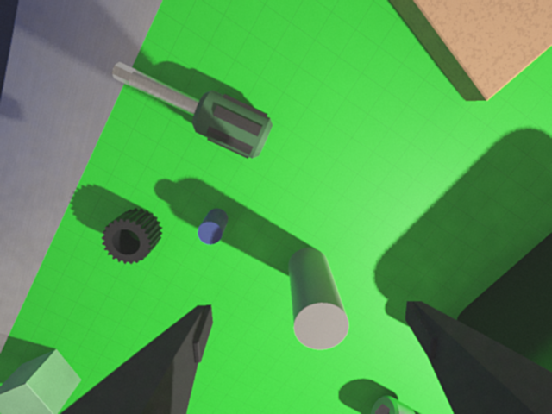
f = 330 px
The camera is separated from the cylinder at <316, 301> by 16.1 centimetres.
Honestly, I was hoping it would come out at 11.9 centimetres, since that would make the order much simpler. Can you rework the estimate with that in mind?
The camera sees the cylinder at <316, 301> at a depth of 16.1 centimetres.
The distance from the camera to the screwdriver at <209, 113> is 17.1 centimetres.
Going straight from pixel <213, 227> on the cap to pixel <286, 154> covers 6.3 centimetres.
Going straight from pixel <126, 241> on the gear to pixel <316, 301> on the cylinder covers 12.8 centimetres.
